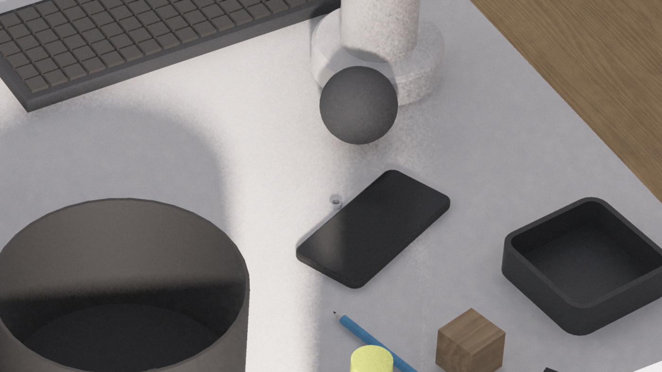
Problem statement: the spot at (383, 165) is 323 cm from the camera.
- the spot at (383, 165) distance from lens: 323 cm
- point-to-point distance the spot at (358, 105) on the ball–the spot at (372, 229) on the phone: 16 cm
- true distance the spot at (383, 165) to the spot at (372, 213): 10 cm
